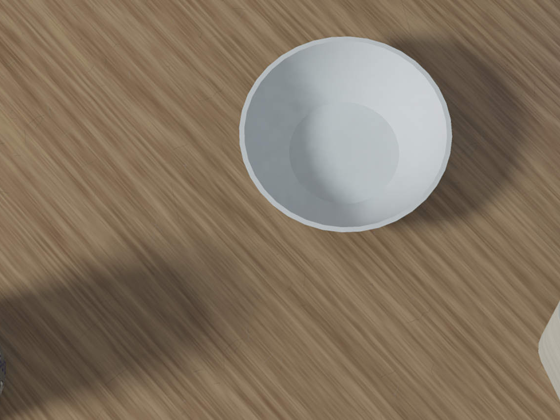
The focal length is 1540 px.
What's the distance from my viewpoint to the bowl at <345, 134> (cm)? 95.3 cm
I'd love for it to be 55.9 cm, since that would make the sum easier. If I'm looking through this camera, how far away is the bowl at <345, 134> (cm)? 95.3 cm
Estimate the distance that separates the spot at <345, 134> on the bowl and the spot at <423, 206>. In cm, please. 6.6 cm
